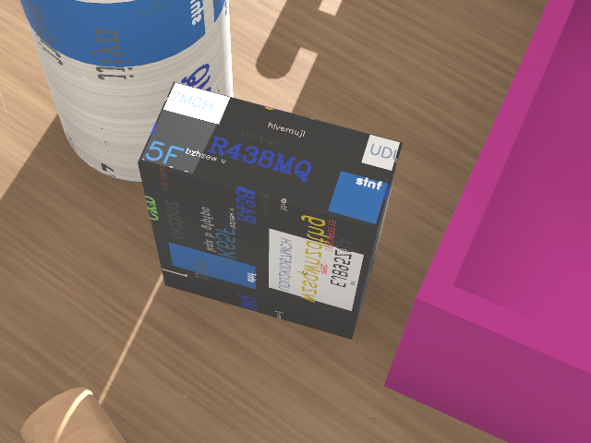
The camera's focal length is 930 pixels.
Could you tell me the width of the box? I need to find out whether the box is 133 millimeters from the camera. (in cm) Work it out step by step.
Distance ≈ 26.2 cm
Endpoints: (141, 178), (377, 241)
Apparent size = √((377 − 141)² + (241 − 178)²) = 244 px
Physical size = distance × apparent size / focal length = 26.2 × 244 / 930 = 6.9 cm
